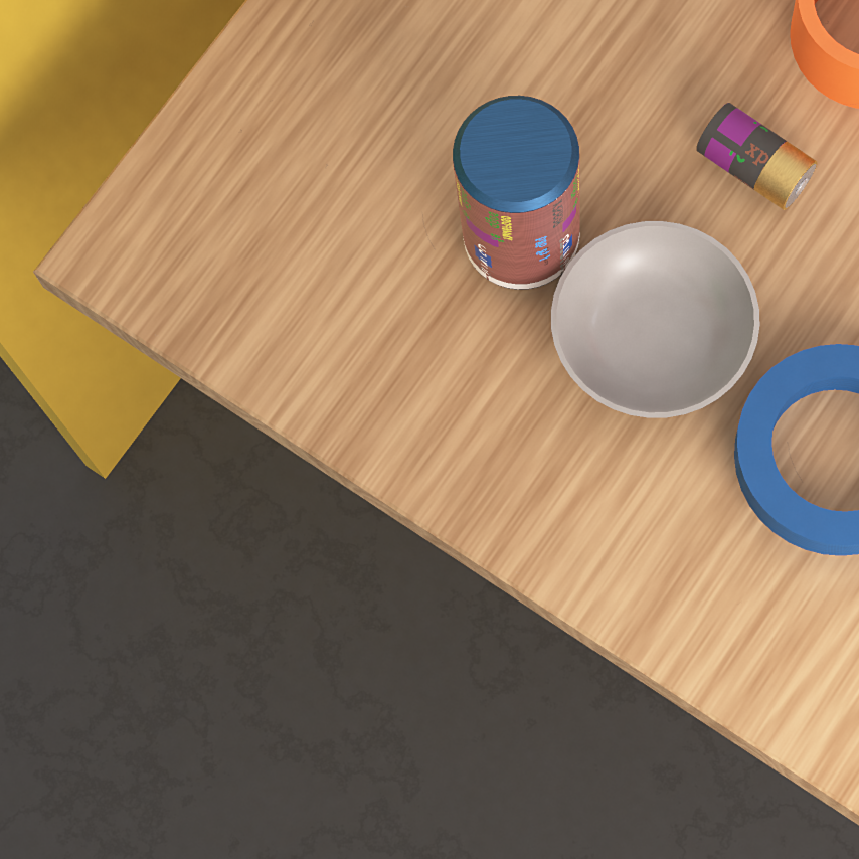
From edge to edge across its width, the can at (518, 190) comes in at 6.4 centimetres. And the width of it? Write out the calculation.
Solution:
Actual size = 6.4 cm (given)
There's nothing to calculate: the width is 6.4 cm.
